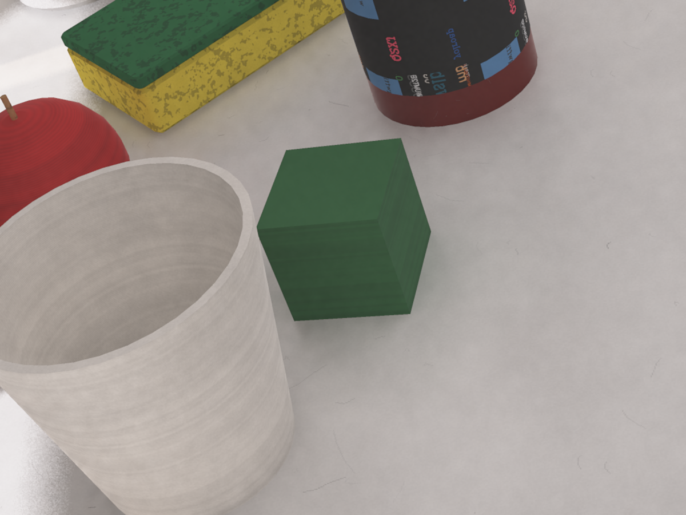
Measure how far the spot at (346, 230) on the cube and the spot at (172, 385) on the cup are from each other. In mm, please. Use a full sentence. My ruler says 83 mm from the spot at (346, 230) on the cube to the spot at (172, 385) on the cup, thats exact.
The distance from the spot at (346, 230) on the cube to the spot at (172, 385) on the cup is 83 mm.
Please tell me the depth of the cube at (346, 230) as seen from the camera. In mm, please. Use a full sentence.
The camera sees the cube at (346, 230) at a depth of 397 mm.
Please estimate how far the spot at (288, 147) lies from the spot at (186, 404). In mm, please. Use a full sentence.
A string stretched from the spot at (288, 147) to the spot at (186, 404) would measure 174 mm.
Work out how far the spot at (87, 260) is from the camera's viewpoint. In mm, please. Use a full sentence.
The spot at (87, 260) has a depth from the camera of 391 mm.
